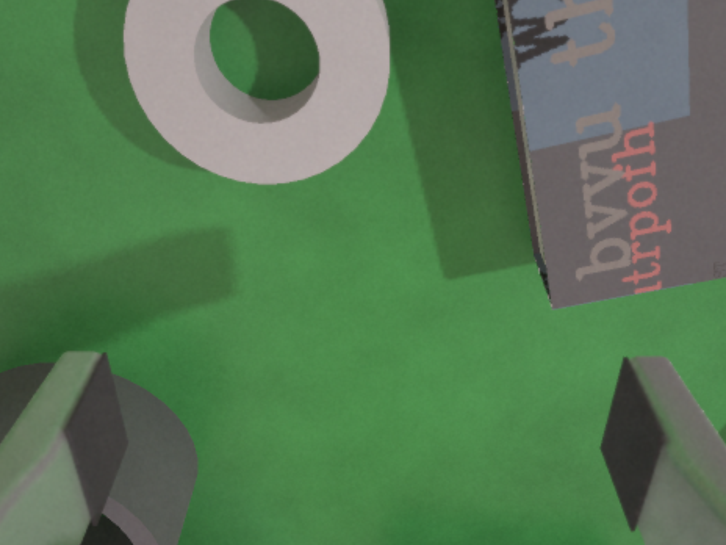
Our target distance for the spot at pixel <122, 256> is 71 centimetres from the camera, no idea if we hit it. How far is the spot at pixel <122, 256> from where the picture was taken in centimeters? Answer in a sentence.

It's roughly 23.3 centimetres from the lens.

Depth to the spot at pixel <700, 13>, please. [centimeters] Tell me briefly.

About 16 centimetres from the camera.

